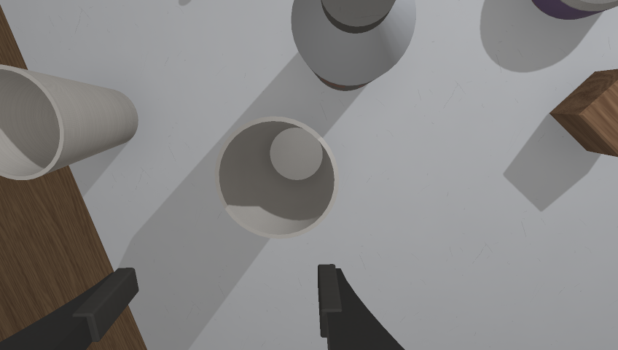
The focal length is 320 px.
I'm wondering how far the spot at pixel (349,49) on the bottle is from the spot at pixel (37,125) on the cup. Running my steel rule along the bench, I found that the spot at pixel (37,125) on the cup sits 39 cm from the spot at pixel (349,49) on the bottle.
According to the information above, 39 cm.
